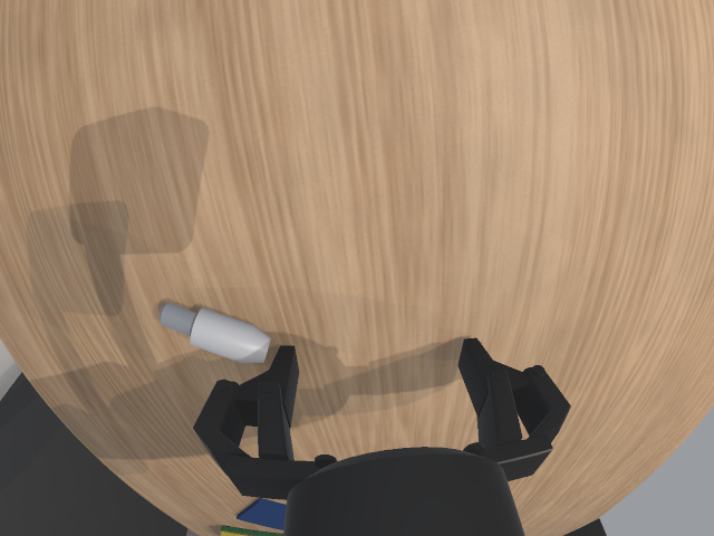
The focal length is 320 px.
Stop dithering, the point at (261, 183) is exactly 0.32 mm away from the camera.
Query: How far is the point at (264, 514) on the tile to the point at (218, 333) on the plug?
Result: 208 mm
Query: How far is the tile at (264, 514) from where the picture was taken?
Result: 198 mm
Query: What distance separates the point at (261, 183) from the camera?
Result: I think there's been a mix-up: it looks like 86 mm, not 0.32 mm.
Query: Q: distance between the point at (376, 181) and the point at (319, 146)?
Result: 19 mm
